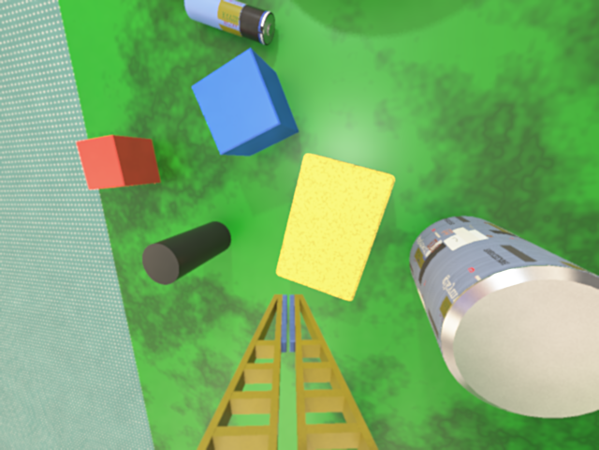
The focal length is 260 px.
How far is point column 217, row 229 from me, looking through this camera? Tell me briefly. Point column 217, row 229 is at a depth of 246 millimeters.
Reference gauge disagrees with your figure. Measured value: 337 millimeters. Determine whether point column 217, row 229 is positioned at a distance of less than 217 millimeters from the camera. Nope
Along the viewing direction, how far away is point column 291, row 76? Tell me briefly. The camera is separated from point column 291, row 76 by 288 millimeters.
